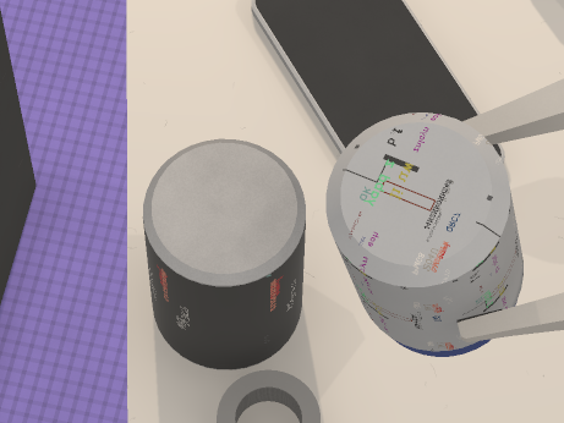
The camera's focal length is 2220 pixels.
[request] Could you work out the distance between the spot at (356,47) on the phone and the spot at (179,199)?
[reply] Roughly 19.2 cm
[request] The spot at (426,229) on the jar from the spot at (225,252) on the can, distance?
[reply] Roughly 23.8 cm
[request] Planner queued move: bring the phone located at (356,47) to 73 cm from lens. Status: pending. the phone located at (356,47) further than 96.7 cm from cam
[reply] Yes
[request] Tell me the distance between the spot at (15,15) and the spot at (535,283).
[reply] Roughly 109 cm
